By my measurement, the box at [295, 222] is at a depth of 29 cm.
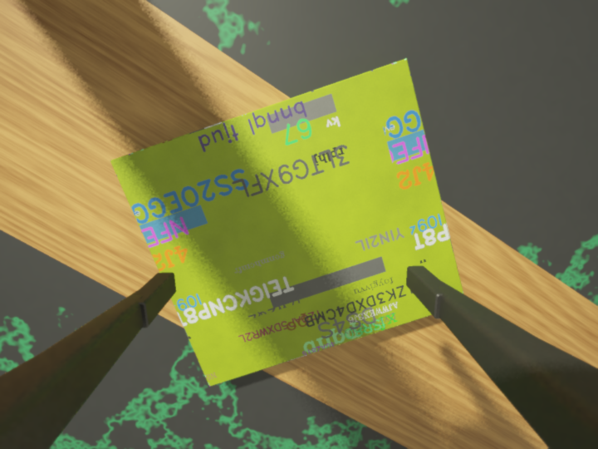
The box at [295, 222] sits 29 cm from the camera.
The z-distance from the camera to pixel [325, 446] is 37 cm.
